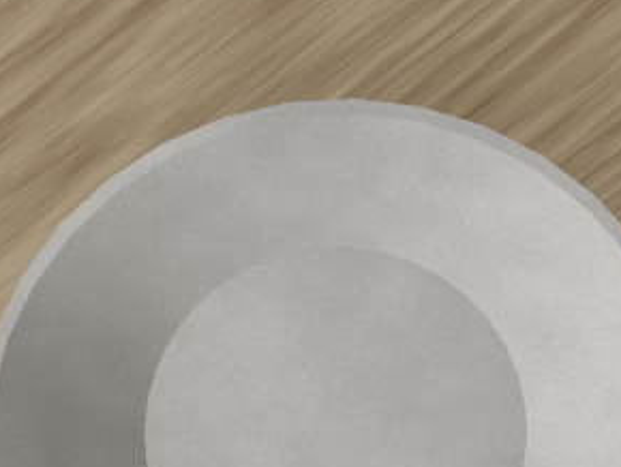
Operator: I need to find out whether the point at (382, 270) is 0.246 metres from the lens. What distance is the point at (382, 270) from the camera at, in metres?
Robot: About 0.237 metres.
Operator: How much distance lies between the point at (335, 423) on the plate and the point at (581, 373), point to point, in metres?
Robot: About 0.054 metres.
